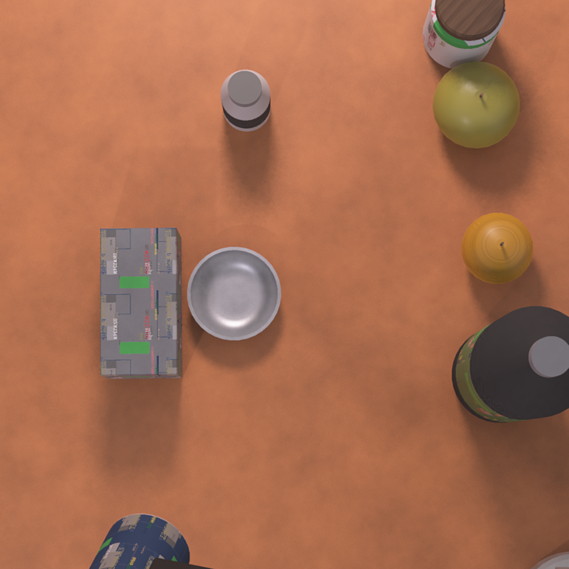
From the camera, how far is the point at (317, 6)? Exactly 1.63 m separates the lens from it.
1.63 m.
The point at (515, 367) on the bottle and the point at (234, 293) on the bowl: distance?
Roughly 0.36 m.
